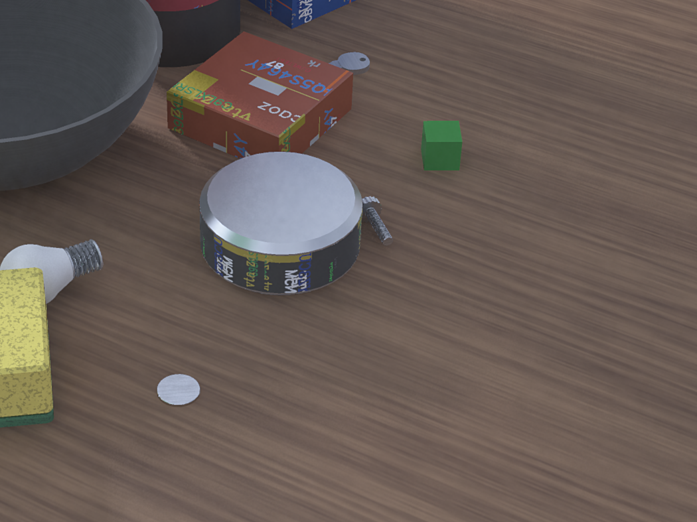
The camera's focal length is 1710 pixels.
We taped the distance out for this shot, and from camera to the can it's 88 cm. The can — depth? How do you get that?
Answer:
Depth ~ 88.0 cm (from the question)
So the depth is 88.0 cm.
